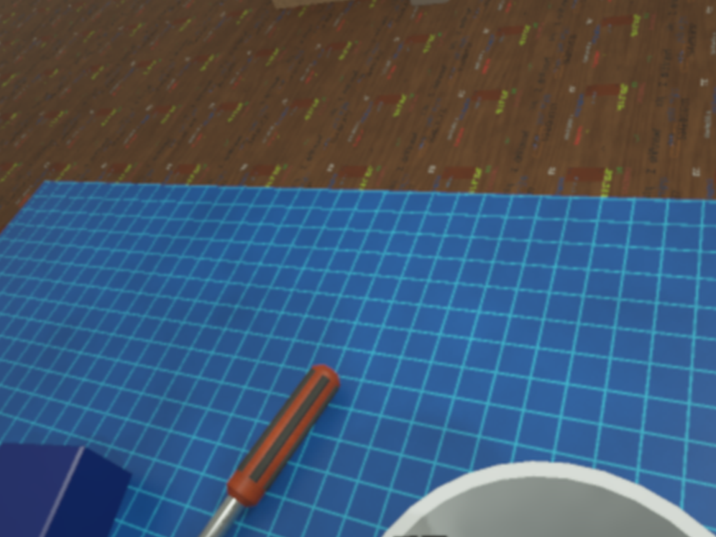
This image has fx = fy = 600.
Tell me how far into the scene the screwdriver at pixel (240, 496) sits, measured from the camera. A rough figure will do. The z-distance from the camera to the screwdriver at pixel (240, 496) is 25 cm.
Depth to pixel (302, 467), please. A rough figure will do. Seen from the camera, pixel (302, 467) lies at a depth of 26 cm.
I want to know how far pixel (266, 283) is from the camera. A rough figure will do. The camera sees pixel (266, 283) at a depth of 34 cm.
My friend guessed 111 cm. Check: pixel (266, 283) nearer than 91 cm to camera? Yes.
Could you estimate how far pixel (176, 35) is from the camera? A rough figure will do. The distance between the lens and pixel (176, 35) is 258 cm.
